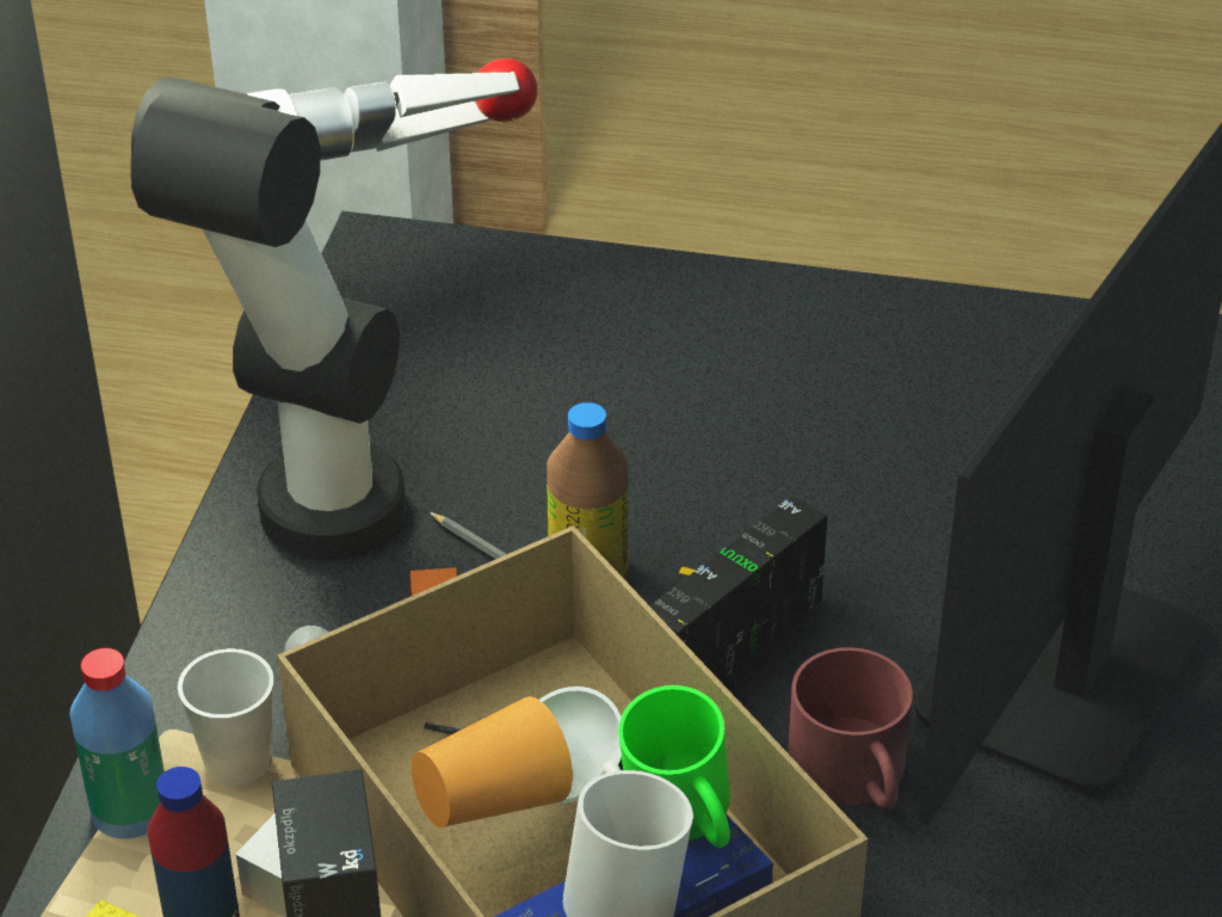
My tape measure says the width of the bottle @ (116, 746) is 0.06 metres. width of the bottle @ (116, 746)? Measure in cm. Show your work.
Physical size ≈ 6.0 cm, as given
So the width is 6.0 cm.
